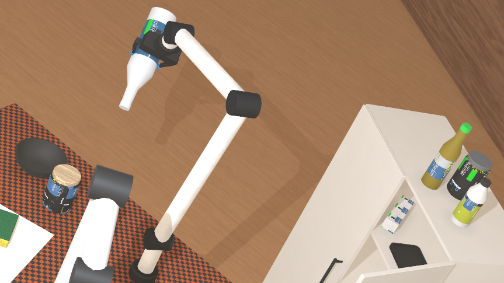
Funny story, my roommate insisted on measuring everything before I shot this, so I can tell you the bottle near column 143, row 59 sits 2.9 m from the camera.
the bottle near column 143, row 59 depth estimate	2.9 m
